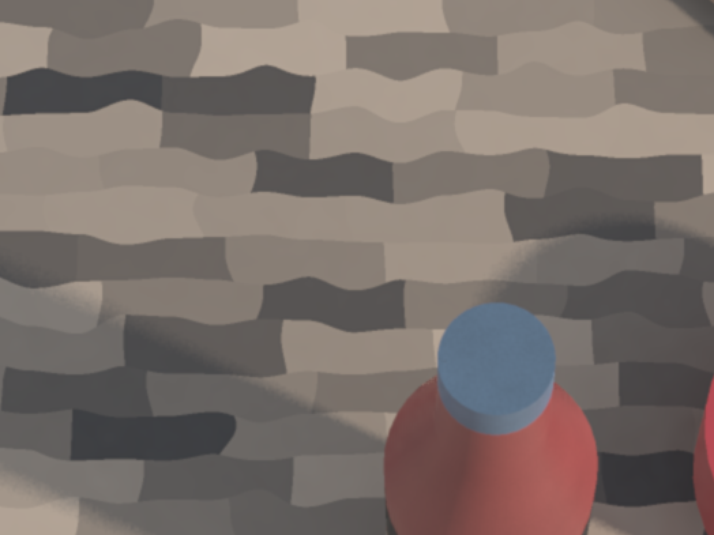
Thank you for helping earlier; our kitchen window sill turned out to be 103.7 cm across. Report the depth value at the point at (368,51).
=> The point at (368,51) sits about 109.7 cm away.
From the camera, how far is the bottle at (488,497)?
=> It's about 86.8 cm away.
